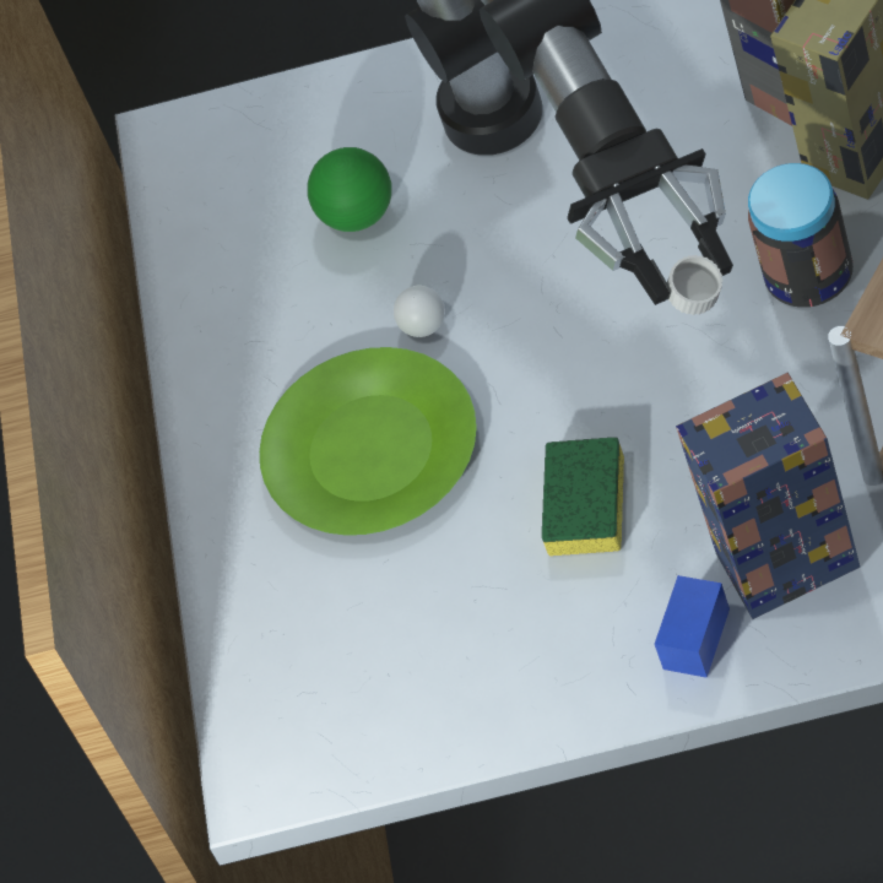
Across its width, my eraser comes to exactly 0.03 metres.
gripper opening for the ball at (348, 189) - 0.06 metres
